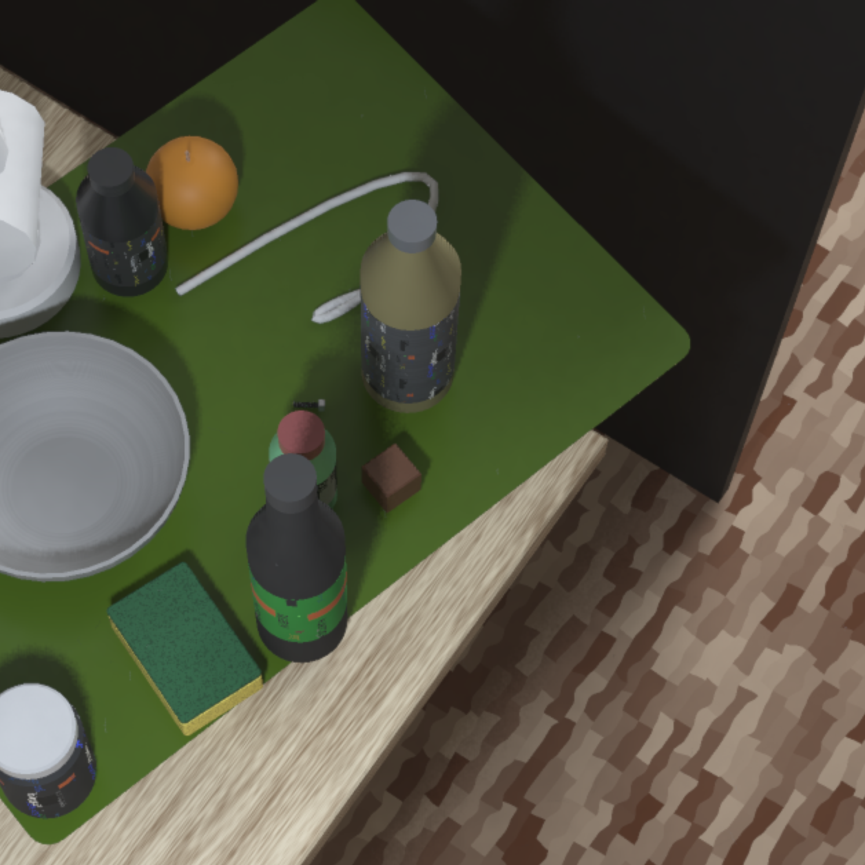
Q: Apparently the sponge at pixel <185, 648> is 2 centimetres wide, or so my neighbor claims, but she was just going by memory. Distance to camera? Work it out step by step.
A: Physical size ≈ 6.2 cm
Edges: (145, 674), (225, 621)
Apparent size = √((225 - 145)² + (674 - 621)²) = 96 px
Focal length ≈ 2270 px
Depth = focal length · physical size / apparent size = 2270 · 6.2 / 96 = 146.6 cm
